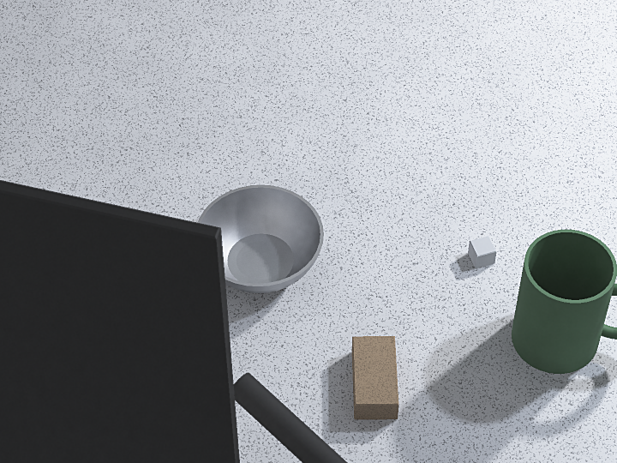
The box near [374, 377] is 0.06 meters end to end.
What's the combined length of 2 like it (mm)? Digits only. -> 120
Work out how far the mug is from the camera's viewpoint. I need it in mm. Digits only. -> 1029
